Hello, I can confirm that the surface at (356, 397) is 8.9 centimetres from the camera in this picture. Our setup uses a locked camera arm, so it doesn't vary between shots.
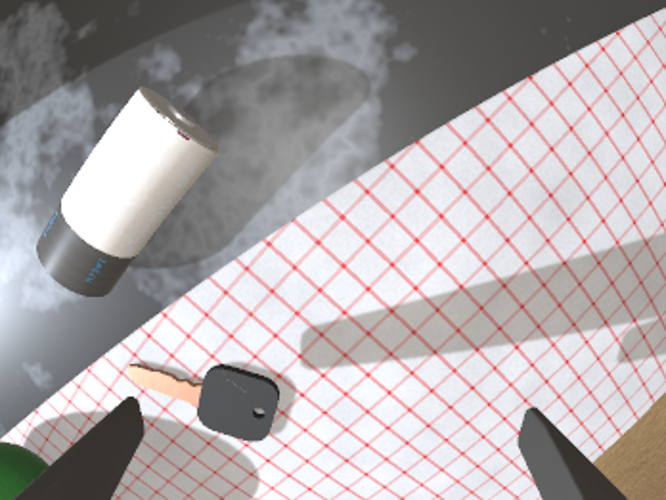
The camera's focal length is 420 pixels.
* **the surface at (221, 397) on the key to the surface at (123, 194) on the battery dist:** 4.9 centimetres
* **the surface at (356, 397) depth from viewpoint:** 8.9 centimetres
